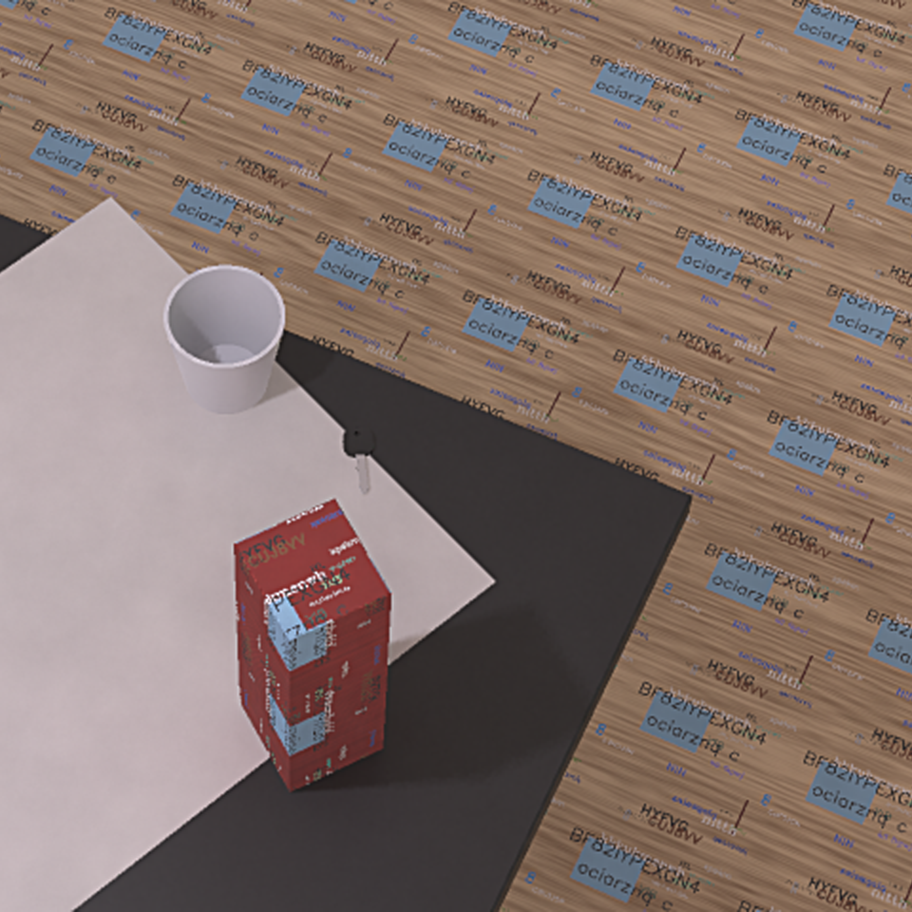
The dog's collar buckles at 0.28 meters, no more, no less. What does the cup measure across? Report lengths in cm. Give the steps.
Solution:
Depth ≈ 210.3 cm
Opposite edges: (170, 340), (280, 340)
Apparent size = 280 − 170 = 110 px
Focal length ≈ 3100 px
True size = depth × apparent size ÷ focal length = 210.3 × 110 ÷ 3100 = 7.5 cm
